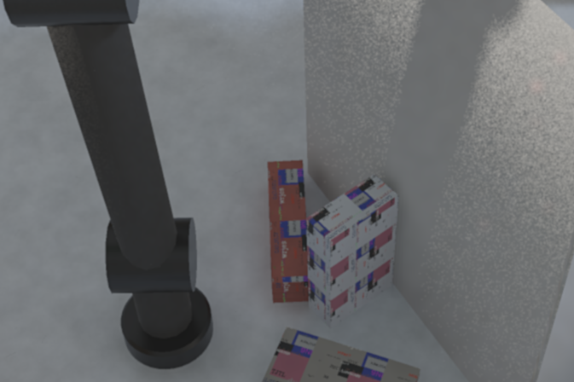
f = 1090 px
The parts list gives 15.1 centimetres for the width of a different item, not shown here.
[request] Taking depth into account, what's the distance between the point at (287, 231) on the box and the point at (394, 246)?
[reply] Around 13.8 centimetres
